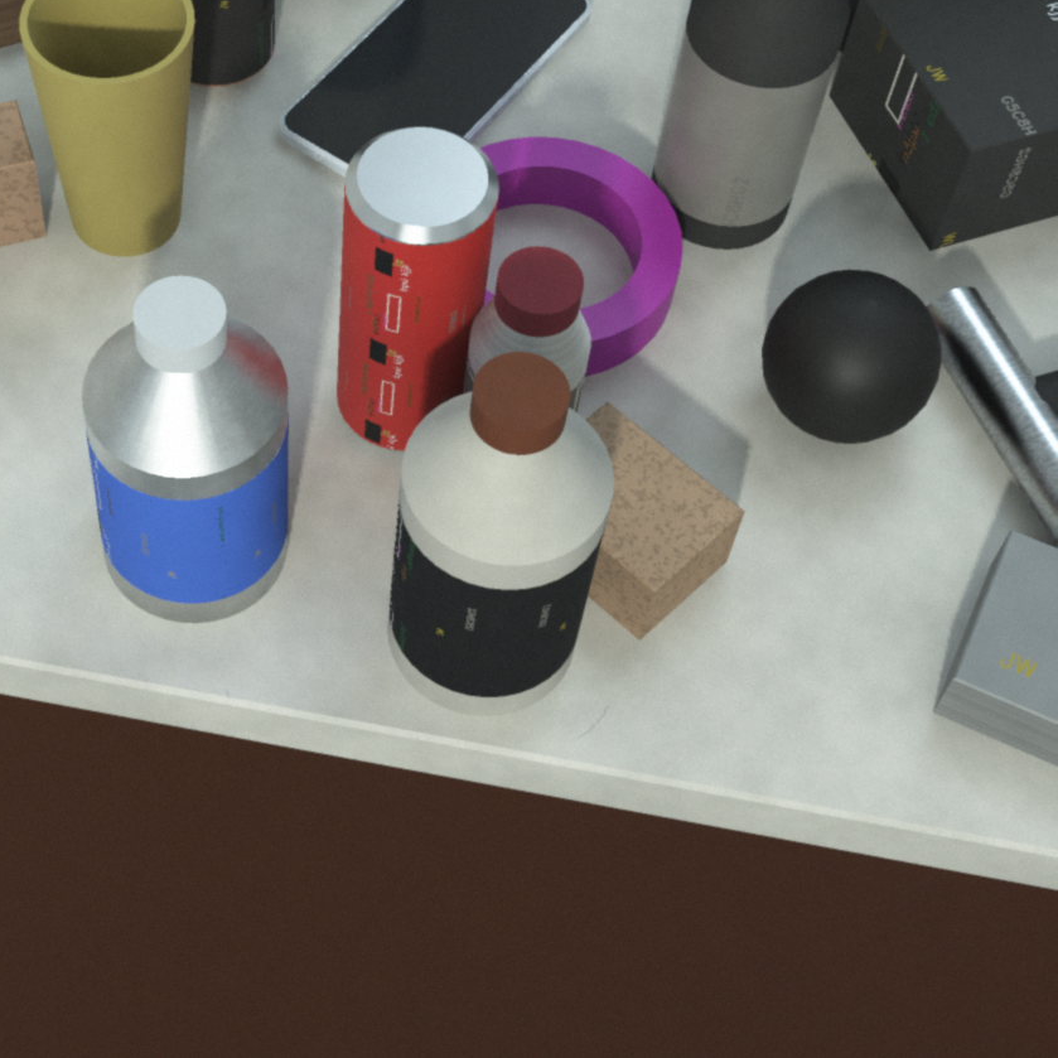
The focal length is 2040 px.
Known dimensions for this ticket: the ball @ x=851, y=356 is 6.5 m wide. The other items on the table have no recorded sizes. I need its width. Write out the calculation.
6.5 m can't be right, so I'll go by the picture.
Depth: about 76.8 cm
Endpoints: (762, 356), (941, 356)
Size in the image = 941 - 762 = 179 px
True size = depth * size in the image / focal length = 76.8 * 179 / 2040 = 6.7 cm
